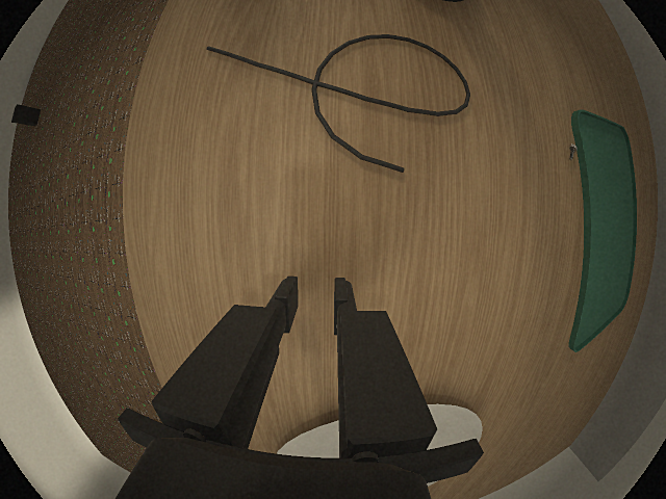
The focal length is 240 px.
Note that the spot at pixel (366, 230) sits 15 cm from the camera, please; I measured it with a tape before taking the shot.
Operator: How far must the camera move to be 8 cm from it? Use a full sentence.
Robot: It works out to 7 cm.
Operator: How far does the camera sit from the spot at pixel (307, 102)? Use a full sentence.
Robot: The spot at pixel (307, 102) is at a depth of 13.4 cm.
